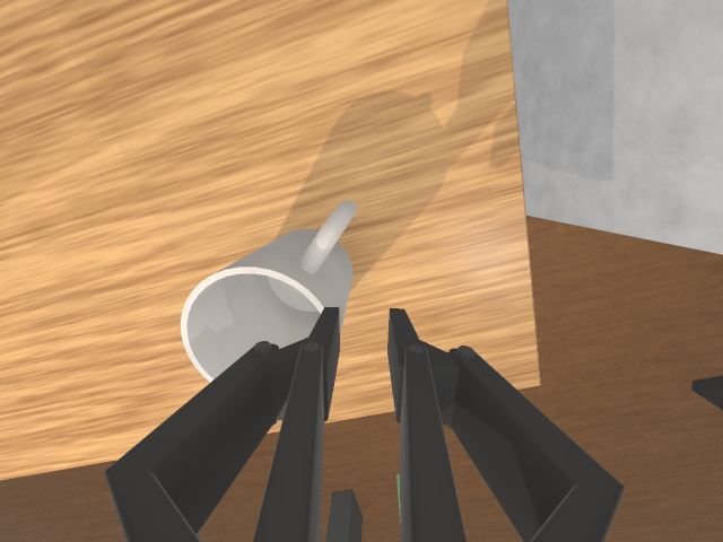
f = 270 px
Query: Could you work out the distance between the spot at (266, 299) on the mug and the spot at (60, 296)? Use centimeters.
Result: 19.7cm.
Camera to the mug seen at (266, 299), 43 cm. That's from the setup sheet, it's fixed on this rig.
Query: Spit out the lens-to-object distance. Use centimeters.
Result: 43cm.
